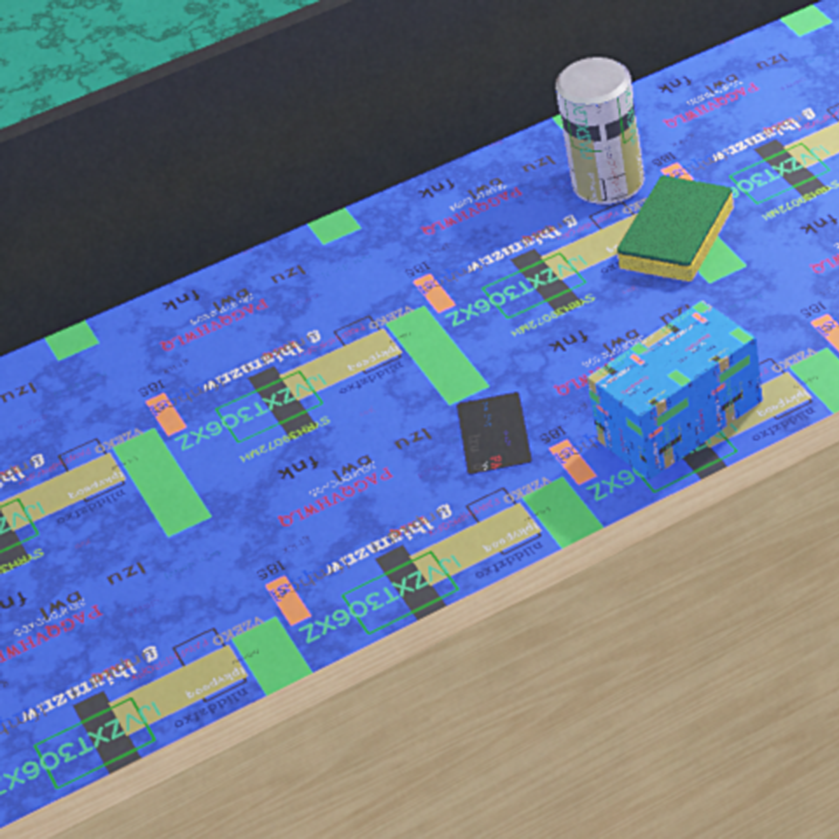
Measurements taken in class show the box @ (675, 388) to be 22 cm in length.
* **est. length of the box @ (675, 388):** 22 cm.
